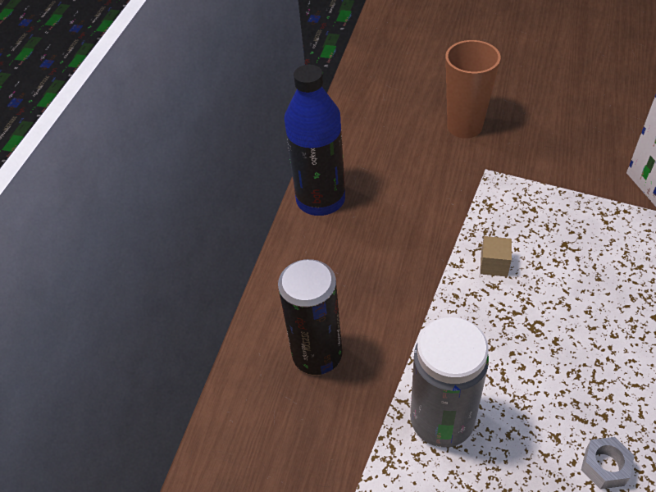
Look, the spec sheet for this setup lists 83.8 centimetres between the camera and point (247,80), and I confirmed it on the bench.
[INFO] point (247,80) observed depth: 83.8 centimetres
